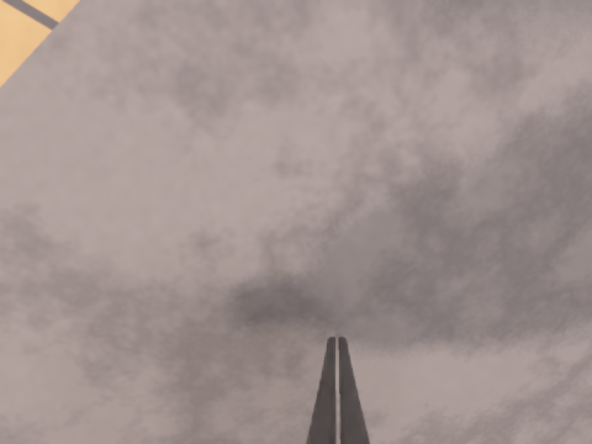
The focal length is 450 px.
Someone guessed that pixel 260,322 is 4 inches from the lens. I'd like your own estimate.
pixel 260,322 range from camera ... 5 inches
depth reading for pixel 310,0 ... 3 inches
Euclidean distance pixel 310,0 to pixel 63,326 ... 4 inches
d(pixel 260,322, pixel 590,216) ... 4 inches
